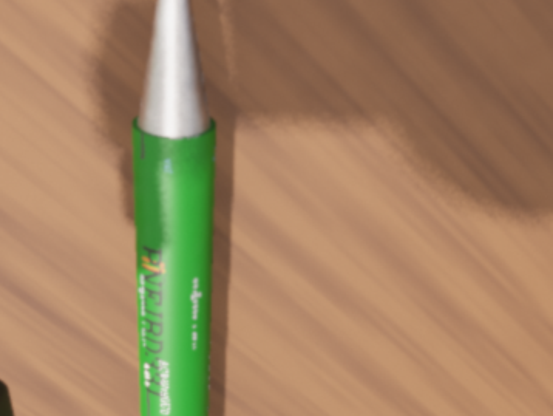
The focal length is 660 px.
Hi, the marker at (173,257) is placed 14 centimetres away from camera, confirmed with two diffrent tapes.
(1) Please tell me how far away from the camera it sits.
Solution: 14 centimetres
